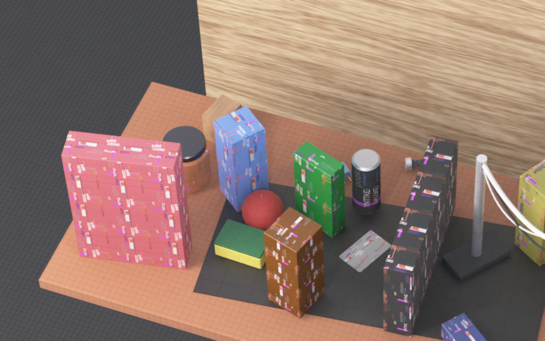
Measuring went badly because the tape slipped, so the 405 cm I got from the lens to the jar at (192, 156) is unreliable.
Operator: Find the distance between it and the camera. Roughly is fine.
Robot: 381 cm.
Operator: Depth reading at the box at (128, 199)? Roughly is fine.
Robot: 363 cm.
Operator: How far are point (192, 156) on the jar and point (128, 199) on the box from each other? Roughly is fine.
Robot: 22 cm.
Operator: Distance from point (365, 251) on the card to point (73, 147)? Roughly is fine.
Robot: 58 cm.
